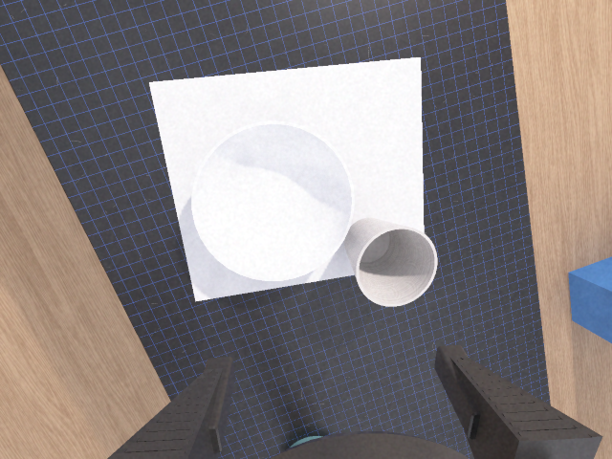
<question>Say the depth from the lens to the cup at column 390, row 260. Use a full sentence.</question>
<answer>The camera is separated from the cup at column 390, row 260 by 45.2 cm.</answer>
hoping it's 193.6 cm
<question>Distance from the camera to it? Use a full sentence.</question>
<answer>The depth of the cup at column 390, row 260 is 45.2 cm.</answer>
